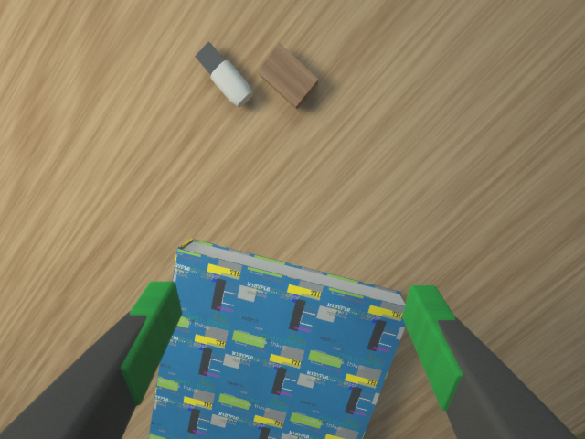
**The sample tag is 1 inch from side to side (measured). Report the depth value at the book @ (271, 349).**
8.5 inches.

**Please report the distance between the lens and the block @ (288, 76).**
7.2 inches.

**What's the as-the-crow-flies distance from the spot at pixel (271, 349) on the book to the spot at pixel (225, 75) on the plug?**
7.6 inches.

